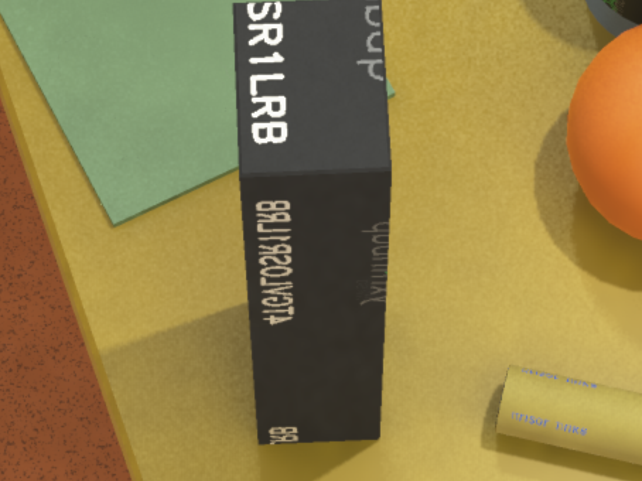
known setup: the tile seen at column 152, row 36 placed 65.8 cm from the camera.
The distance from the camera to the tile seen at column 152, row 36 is 65.8 cm.
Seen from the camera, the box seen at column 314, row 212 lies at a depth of 50.8 cm.
